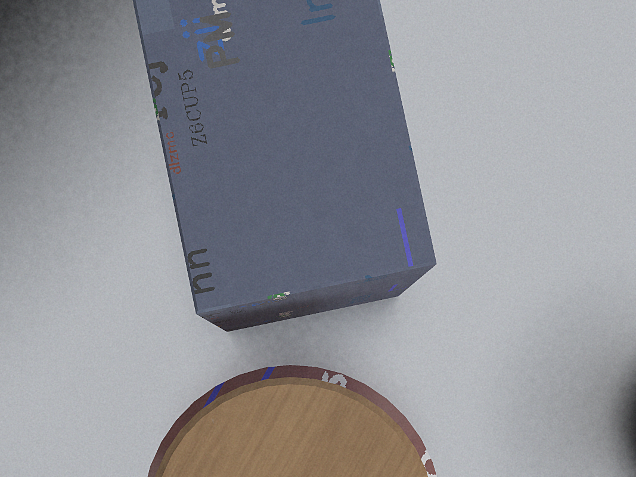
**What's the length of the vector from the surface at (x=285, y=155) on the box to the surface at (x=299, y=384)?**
approximately 6.7 cm

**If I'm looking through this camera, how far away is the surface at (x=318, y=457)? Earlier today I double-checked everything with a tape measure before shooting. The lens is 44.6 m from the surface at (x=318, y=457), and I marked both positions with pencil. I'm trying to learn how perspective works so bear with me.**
I think there's been a mix-up: it looks like 44.6 cm, not 44.6 m.

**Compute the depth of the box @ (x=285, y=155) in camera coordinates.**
approximately 42.7 cm

